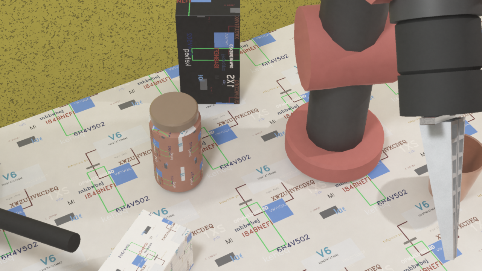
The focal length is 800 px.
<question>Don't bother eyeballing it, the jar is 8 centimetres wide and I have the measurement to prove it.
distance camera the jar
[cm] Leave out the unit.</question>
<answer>125</answer>
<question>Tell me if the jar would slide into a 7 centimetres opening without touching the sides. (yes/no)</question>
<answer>No</answer>
